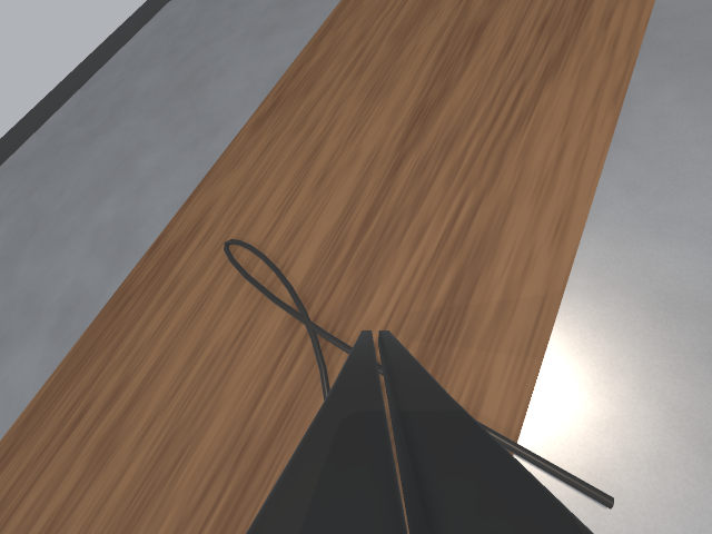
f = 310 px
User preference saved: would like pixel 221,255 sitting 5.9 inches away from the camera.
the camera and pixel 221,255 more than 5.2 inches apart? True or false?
True.
